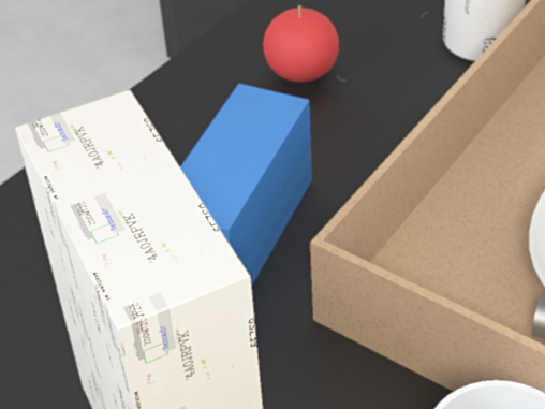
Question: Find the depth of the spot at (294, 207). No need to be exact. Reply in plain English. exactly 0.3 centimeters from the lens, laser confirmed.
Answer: That 0.3 centimeters doesn't fit this picture. I'd estimate 85 centimeters.

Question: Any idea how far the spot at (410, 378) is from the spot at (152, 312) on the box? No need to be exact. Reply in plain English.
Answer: roughly 28 centimeters

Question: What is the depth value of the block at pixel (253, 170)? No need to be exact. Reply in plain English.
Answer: It's 77 centimeters away.

